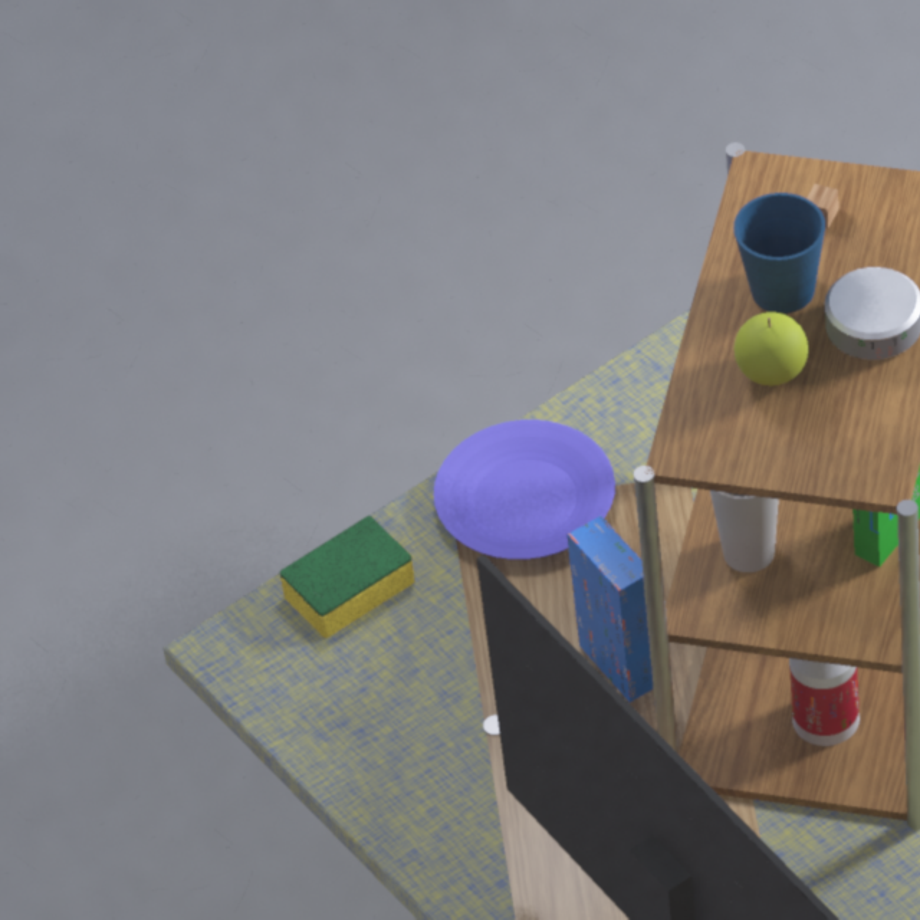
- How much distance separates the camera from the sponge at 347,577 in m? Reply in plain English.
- The sponge at 347,577 sits about 4.81m away.
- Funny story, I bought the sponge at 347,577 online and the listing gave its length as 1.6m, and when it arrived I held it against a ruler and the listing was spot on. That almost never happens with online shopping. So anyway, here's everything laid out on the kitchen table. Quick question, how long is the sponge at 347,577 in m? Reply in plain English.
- That 1.6m doesn't fit this picture. I'd estimate 0.12m.
